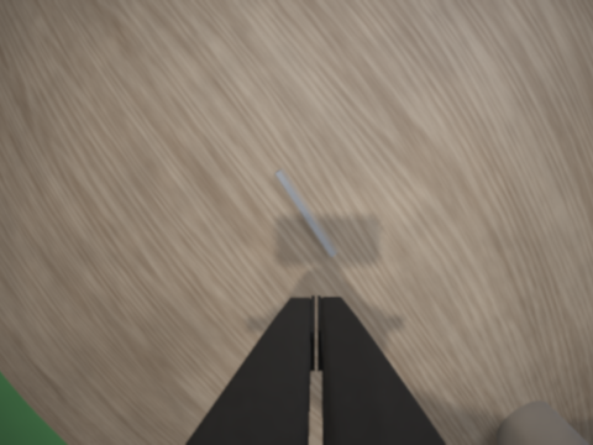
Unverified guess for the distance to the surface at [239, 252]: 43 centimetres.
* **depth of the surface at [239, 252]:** 22.6 centimetres
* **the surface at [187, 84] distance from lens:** 20 centimetres
